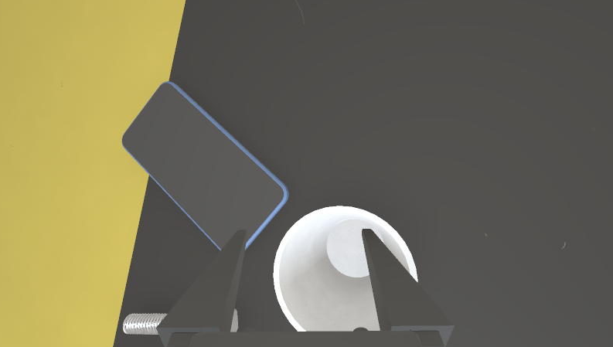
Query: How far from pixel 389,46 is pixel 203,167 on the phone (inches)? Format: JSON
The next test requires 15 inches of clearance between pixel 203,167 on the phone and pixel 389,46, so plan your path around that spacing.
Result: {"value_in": 6.9}
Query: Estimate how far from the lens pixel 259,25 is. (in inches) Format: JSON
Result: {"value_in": 10.2}
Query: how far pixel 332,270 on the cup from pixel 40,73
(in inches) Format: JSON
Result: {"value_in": 14.1}
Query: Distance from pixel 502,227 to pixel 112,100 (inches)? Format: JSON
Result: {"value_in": 13.7}
